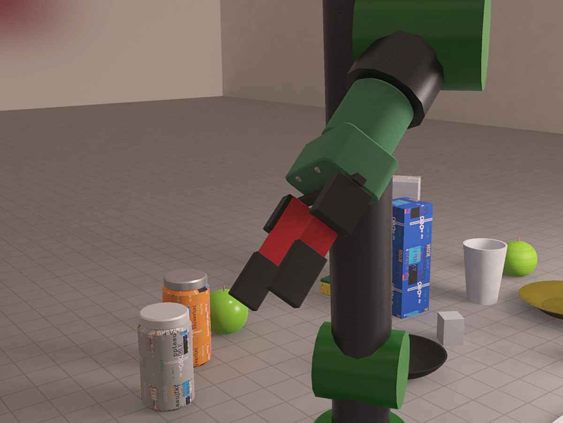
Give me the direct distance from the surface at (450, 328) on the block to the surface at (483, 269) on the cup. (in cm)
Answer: 20.3 centimeters
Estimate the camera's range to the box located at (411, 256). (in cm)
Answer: 127.2 centimeters
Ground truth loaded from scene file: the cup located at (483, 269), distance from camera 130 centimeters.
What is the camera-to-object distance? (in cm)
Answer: 130 centimeters
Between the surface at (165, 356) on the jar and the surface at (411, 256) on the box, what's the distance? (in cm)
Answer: 49.4 centimeters
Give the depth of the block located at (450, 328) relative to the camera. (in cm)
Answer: 114.5 centimeters
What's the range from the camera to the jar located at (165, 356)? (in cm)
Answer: 93.4 centimeters
